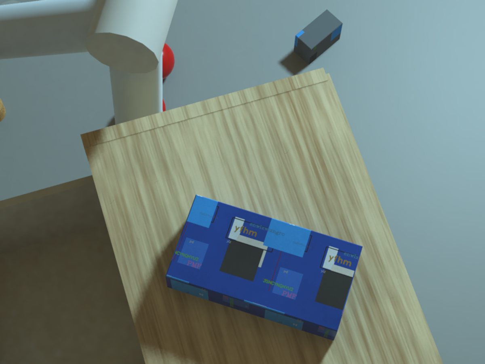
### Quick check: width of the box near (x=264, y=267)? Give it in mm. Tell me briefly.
Maybe 85mm.

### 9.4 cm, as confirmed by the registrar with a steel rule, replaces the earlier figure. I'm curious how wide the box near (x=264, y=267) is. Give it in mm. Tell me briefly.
94mm wide.

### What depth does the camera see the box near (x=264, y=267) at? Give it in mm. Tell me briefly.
That's 973mm.

